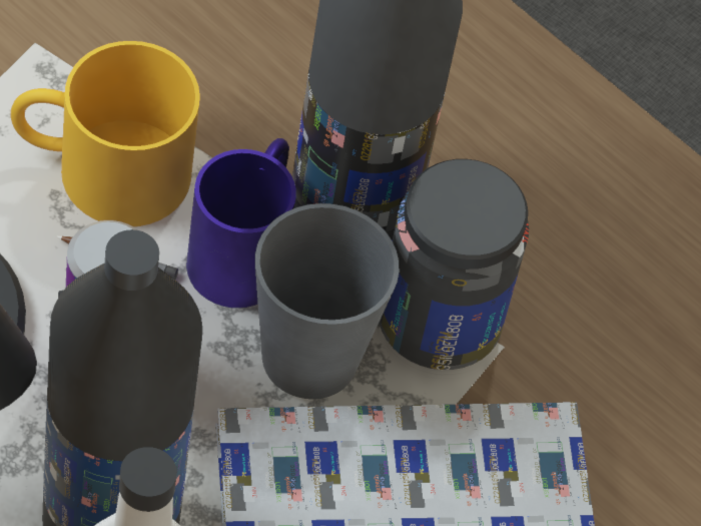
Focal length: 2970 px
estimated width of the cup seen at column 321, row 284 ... 0.09 m
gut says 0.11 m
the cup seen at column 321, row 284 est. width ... 0.09 m
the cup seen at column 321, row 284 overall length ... 0.13 m
